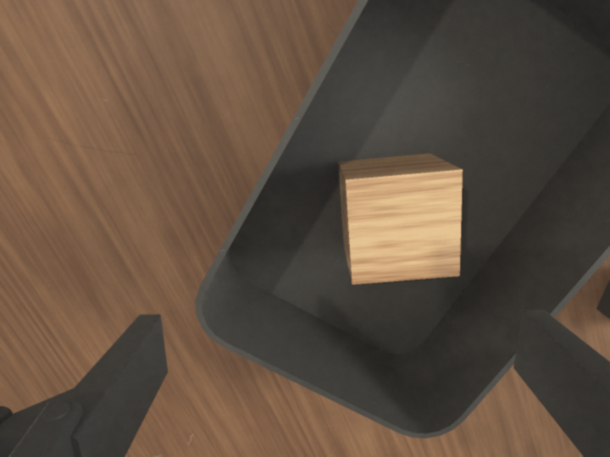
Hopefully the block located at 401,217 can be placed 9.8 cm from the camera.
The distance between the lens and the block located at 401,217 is 20 cm.
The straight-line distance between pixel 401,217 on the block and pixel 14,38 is 23.2 cm.
